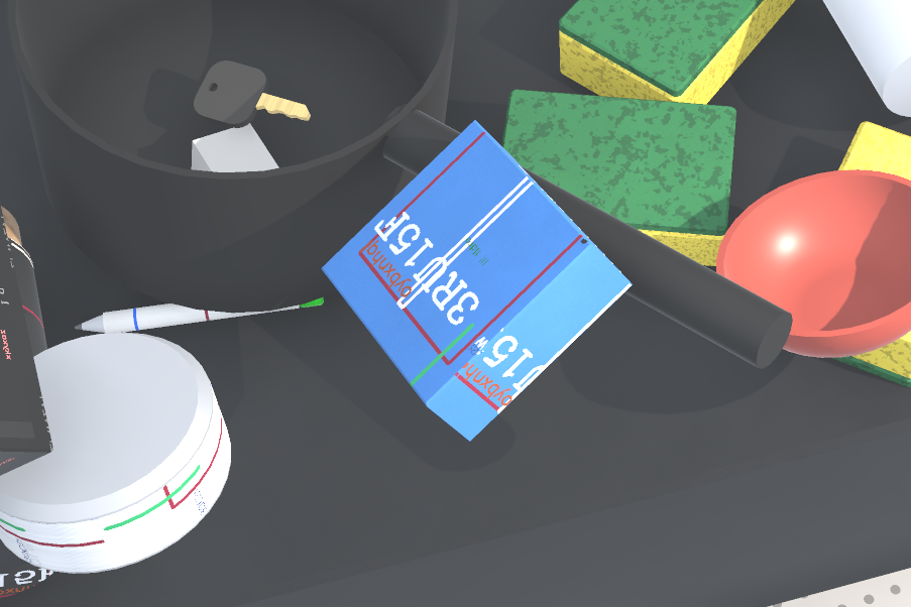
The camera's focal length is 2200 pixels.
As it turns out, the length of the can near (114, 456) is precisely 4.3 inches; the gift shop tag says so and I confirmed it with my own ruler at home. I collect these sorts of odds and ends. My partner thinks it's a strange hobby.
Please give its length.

4.3 inches.

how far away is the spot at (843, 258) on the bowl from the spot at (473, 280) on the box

Approximately 8.6 inches.

